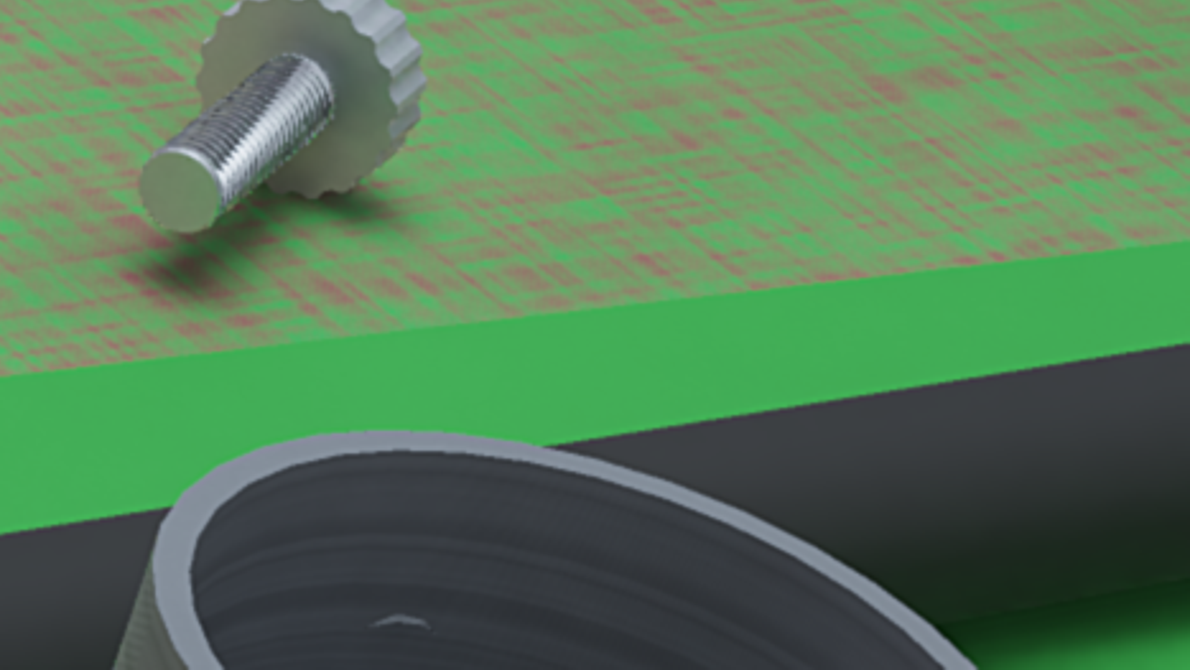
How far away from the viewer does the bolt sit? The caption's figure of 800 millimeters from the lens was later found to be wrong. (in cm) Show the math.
Actual size: about 2.3 cm
Edge pixels: (204, 41), (350, 187)
Size in the image = sqrt((350 - 204)^2 + (187 - 41)^2) = 206 px
Focal length: about 9400 px
Distance = focal length * actual size / size in the image = 9400 * 2.3 / 206 = 105.0 cm
